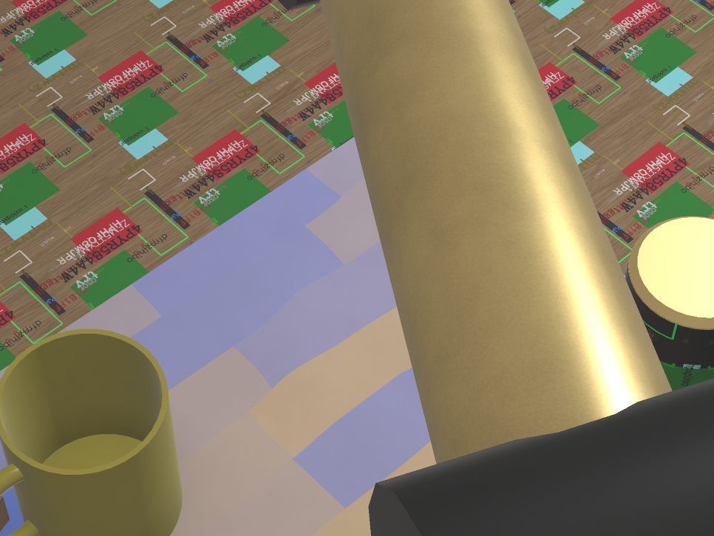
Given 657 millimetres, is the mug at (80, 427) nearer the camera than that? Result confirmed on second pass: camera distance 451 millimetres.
yes
